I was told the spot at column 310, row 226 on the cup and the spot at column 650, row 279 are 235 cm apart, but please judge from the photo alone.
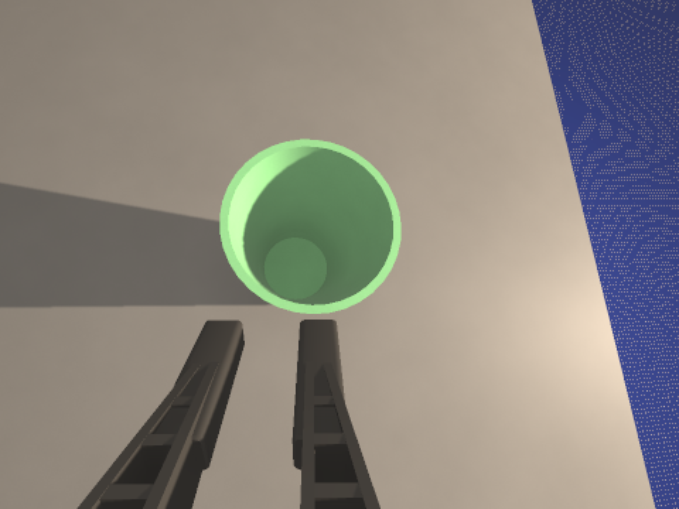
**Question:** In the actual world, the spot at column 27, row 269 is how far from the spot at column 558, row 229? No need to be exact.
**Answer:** 36 cm

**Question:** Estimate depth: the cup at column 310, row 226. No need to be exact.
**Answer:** 19 cm

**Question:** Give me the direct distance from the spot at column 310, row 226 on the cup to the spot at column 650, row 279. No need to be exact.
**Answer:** 167 cm

